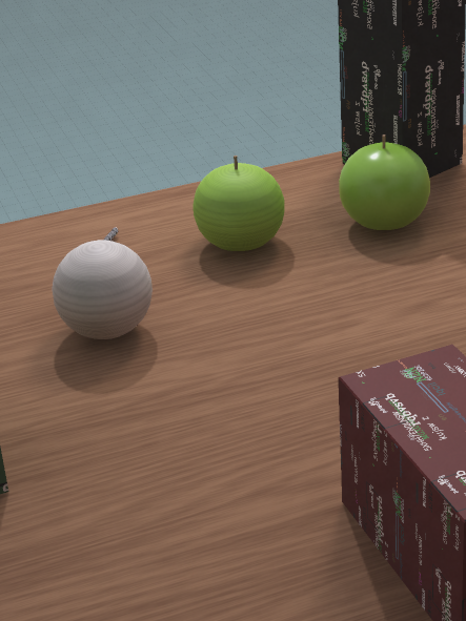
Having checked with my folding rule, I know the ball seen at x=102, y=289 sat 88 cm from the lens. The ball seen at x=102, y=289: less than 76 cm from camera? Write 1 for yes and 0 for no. 0
